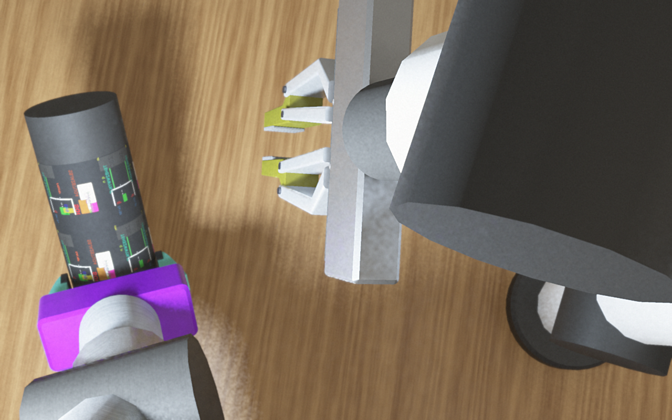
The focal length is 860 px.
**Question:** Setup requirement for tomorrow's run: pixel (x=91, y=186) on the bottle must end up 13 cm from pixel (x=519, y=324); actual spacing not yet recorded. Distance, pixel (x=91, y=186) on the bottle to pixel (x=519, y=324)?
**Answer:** Around 43.2 cm.

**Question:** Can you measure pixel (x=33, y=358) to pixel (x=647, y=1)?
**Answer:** Estimated: 79.3 cm.

